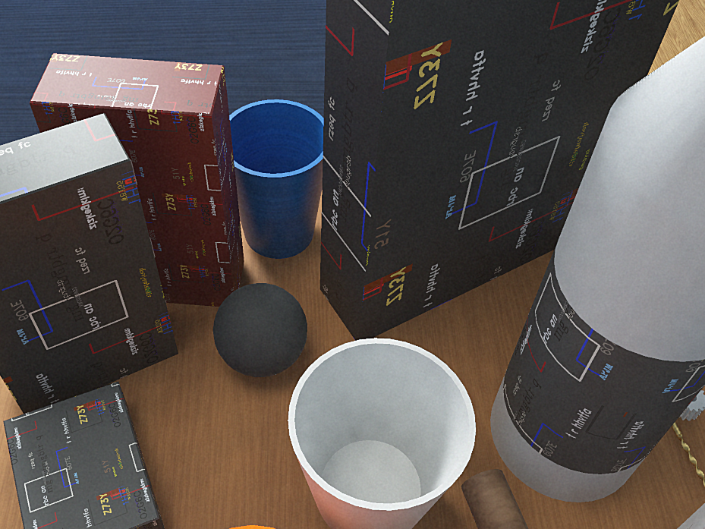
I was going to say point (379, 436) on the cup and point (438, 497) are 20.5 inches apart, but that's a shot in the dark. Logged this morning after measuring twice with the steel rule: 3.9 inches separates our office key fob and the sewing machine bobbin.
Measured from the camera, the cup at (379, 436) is 17.8 inches away.
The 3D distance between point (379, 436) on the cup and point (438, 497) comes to 3.8 inches.
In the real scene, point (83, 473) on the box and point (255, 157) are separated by 9.1 inches, point to point.
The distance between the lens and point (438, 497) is 14.2 inches.
